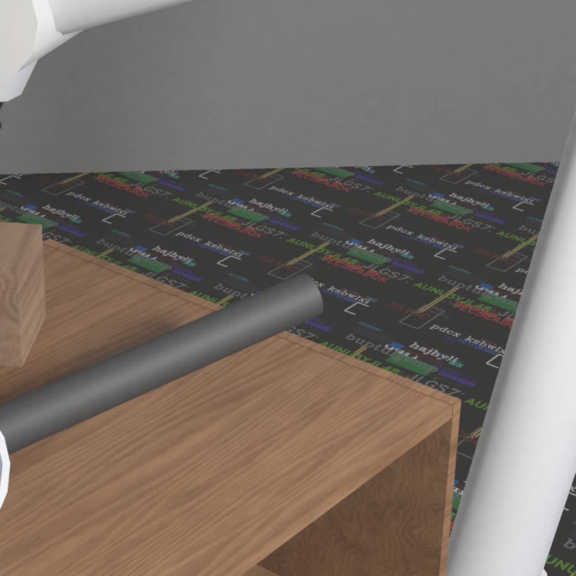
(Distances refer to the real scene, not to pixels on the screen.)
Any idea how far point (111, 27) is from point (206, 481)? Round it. About 366 cm.
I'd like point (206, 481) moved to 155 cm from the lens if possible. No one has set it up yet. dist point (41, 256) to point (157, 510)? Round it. About 20 cm.
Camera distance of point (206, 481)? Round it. About 76 cm.
